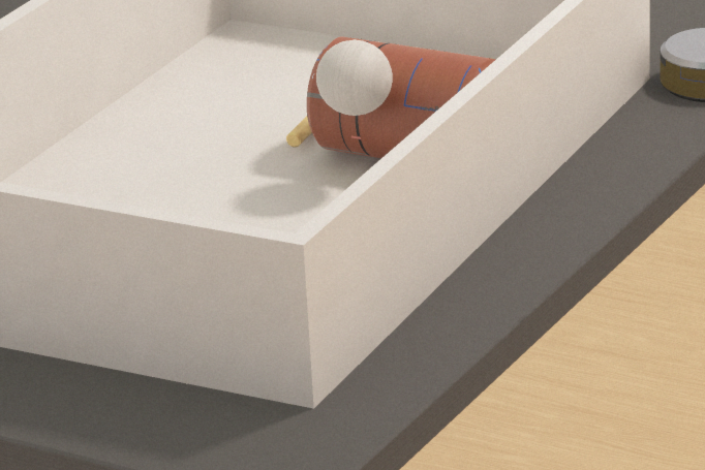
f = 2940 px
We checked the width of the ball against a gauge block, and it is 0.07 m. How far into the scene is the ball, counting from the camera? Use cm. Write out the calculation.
Real size ≈ 7.0 cm (as stated)
Edge pixels: (316, 77), (392, 77)
Size in the image = 392 - 316 = 76 px
Distance from the camera = focal length × real size / size in the image = 2940 × 7.0 / 76 = 270.8 cm
